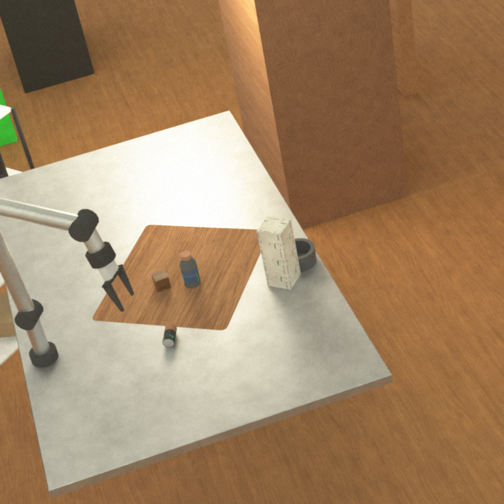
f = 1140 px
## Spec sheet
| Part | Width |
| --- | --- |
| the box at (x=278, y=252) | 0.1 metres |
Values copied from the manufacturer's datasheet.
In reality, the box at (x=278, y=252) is 0.1 metres wide.
